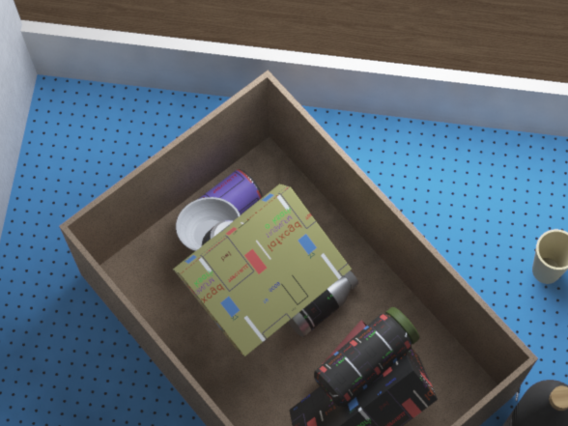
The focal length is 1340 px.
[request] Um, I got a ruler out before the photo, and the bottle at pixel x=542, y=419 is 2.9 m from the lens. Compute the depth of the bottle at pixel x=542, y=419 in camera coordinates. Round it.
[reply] 2.9 m.
